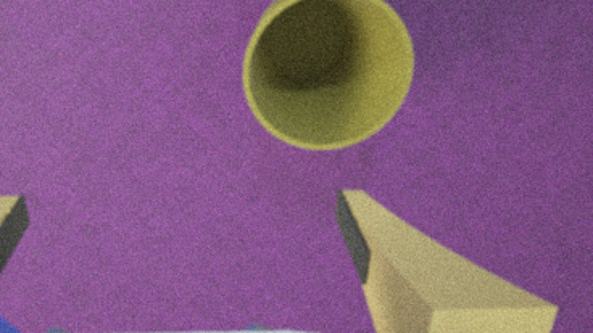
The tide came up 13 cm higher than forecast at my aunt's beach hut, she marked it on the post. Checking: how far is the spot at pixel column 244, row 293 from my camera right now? Close to 42.4 cm.
